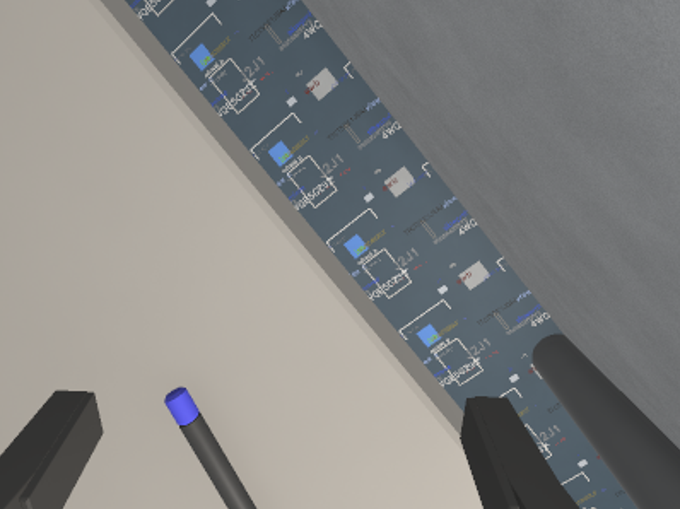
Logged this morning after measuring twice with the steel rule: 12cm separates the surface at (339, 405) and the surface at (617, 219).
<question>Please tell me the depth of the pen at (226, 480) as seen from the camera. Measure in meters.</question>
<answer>0.125</answer>
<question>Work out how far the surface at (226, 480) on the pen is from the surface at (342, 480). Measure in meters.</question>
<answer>0.03</answer>
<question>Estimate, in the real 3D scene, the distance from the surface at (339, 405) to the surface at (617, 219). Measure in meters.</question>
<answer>0.12</answer>
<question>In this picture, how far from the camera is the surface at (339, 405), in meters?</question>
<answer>0.125</answer>
